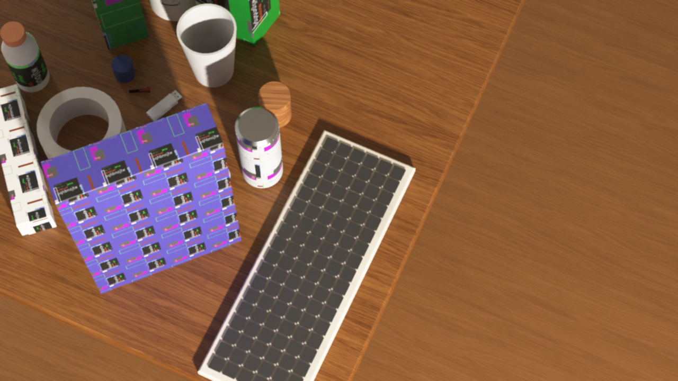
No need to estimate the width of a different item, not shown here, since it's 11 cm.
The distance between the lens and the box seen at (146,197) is 142 cm.
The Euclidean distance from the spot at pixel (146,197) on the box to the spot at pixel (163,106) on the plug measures 31 cm.
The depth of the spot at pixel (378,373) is 246 cm.
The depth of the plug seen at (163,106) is 171 cm.
